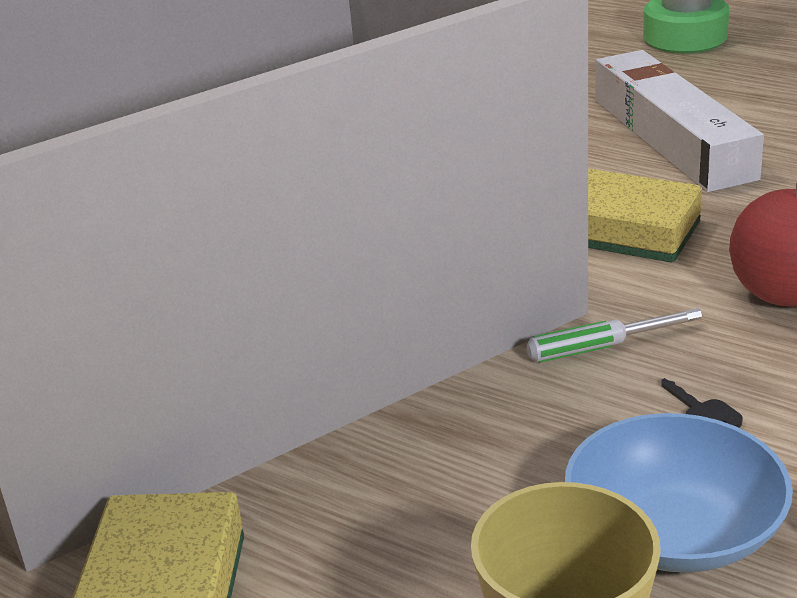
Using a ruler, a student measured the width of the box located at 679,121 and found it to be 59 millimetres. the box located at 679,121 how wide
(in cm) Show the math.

Real span = 5.9 cm (from the question)
Answer: 5.9 cm
